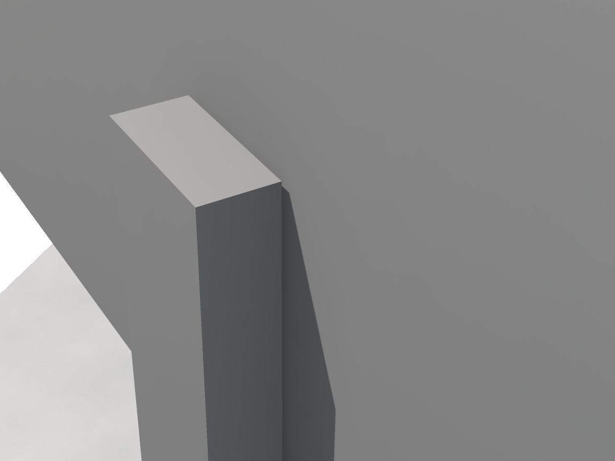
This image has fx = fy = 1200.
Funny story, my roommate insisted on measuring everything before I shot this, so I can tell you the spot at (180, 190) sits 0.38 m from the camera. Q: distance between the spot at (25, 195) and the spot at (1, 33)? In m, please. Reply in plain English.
I get 0.103 m.
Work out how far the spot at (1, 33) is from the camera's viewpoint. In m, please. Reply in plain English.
The camera is 0.643 m from the spot at (1, 33).
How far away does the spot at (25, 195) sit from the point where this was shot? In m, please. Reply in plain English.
The camera is 0.7 m from the spot at (25, 195).
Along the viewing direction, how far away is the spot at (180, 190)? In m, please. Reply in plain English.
No need to estimate: it's 0.38 m.
